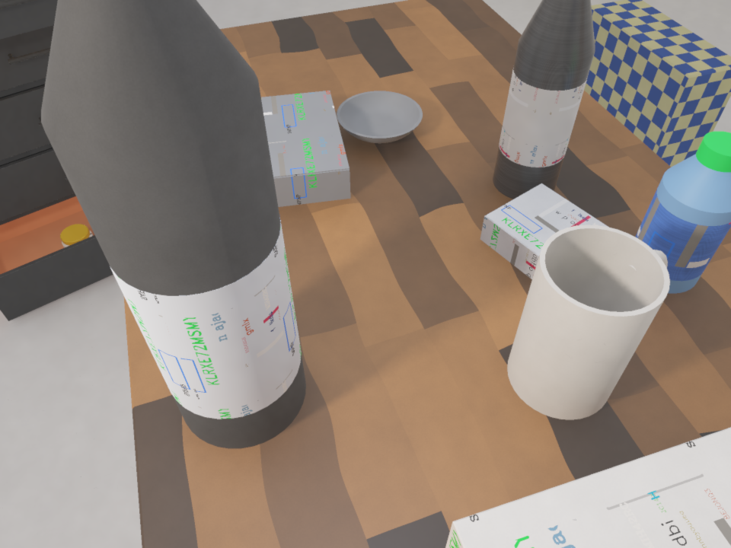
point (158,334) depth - 300 millimetres.
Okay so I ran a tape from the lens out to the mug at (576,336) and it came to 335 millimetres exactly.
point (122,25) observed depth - 200 millimetres.
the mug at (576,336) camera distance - 335 millimetres.
